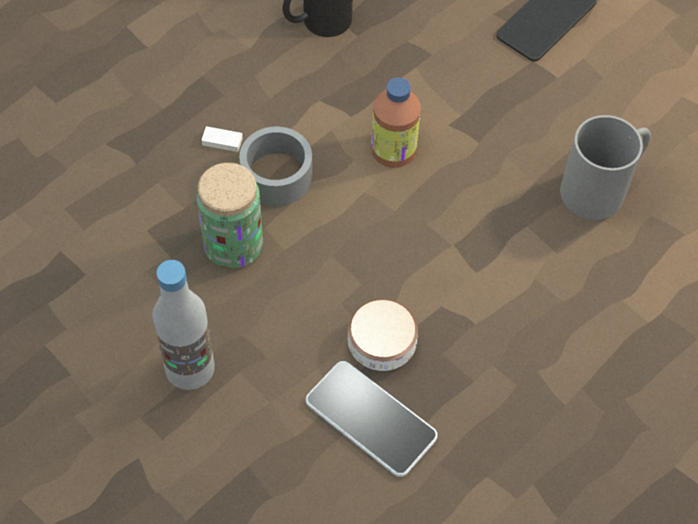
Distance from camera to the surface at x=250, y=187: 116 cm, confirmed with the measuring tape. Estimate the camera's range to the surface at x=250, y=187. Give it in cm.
116 cm
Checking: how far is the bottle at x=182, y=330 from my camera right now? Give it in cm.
about 108 cm
